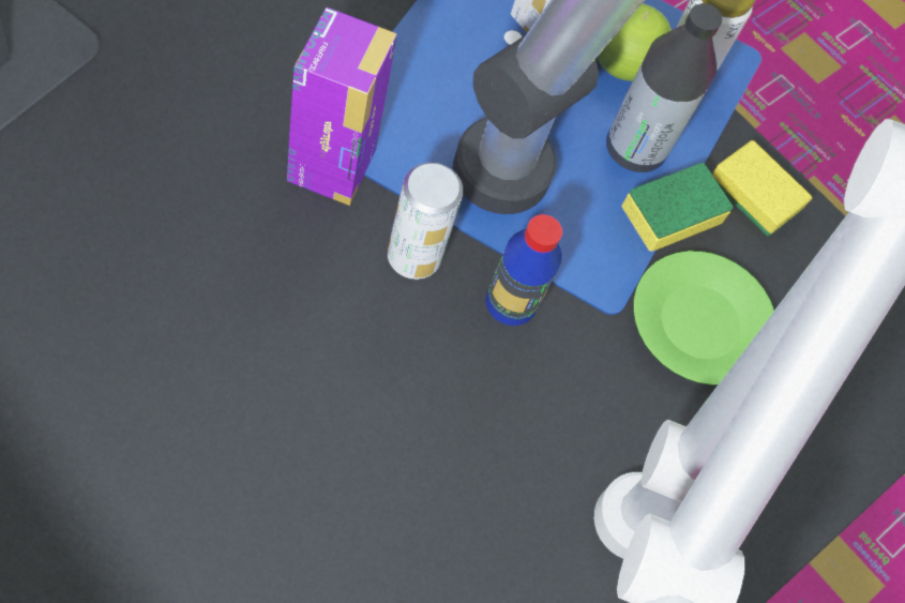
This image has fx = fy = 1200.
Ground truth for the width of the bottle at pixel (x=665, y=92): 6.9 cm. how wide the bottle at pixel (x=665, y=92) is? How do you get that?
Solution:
Actual size = 6.9 cm (given)
There's nothing to calculate: the width is 6.9 cm.
